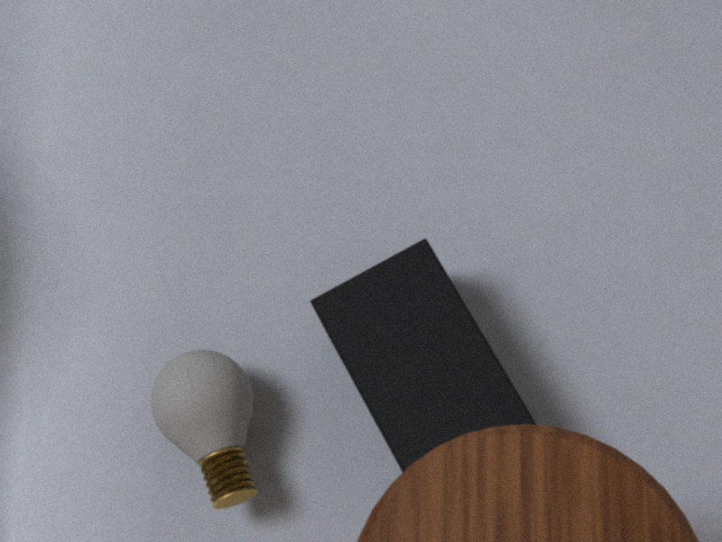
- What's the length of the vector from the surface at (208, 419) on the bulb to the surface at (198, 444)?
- 0.7 centimetres
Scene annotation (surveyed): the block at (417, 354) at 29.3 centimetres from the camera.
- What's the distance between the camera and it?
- 29.3 centimetres
